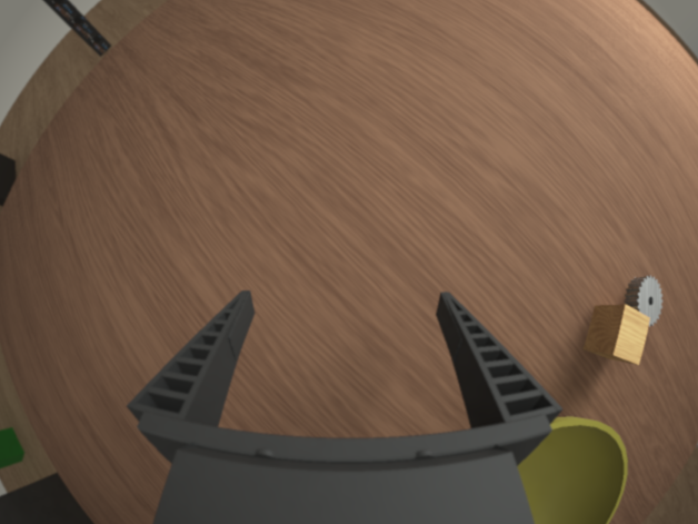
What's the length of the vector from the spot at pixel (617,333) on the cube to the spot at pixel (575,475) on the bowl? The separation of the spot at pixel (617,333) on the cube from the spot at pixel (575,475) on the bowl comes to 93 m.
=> I think there's been a mix-up: it looks like 93 millimeters, not 93 m.
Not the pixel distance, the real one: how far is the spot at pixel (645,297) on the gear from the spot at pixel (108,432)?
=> 382 millimeters
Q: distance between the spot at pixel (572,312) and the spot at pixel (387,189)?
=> 129 millimeters
